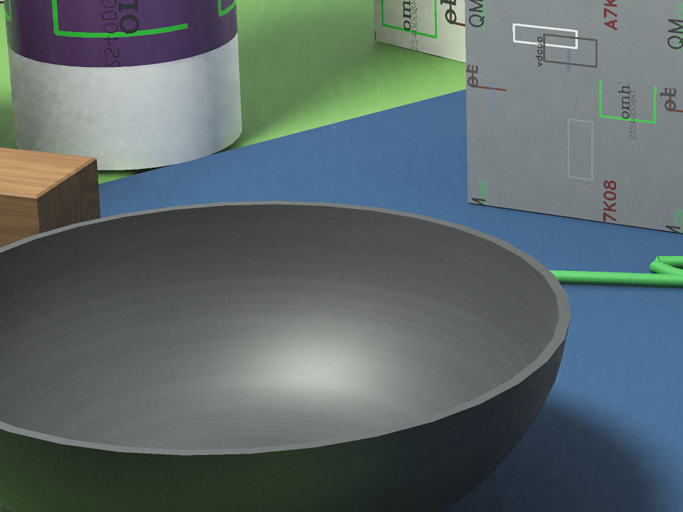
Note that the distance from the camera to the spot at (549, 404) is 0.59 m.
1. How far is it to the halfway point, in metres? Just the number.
0.295
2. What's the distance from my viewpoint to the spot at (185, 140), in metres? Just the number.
0.754
